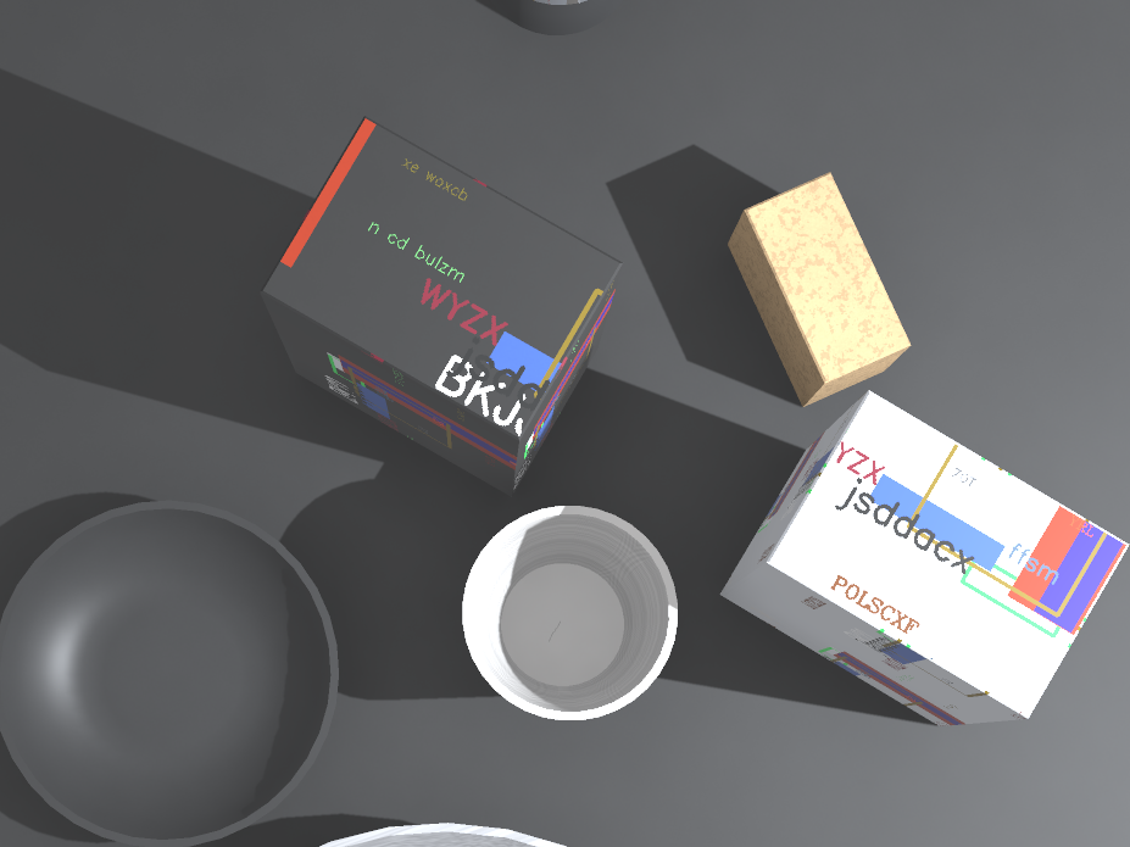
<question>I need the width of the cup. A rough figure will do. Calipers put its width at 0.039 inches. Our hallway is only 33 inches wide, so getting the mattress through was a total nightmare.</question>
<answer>Roughly 3 inches. The 0.039 inches figure must have the wrong number or unit.</answer>
